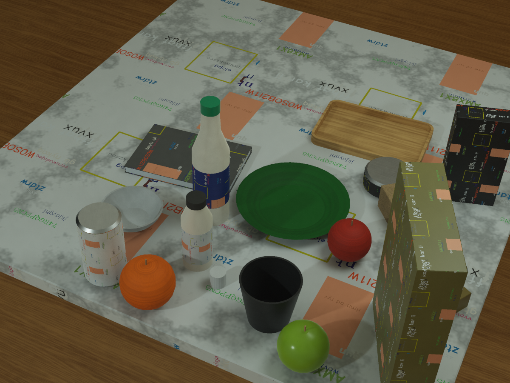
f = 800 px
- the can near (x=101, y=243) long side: 133 mm
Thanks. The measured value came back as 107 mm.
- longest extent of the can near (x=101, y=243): 107 mm
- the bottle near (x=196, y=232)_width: 38 mm
